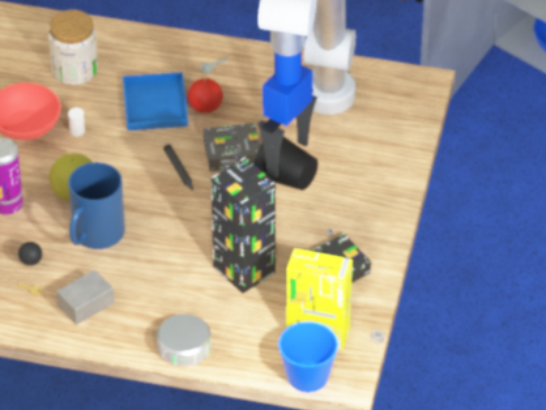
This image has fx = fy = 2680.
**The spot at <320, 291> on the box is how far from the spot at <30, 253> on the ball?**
approximately 50 cm

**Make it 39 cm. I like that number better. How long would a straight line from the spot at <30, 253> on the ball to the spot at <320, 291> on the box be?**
approximately 50 cm

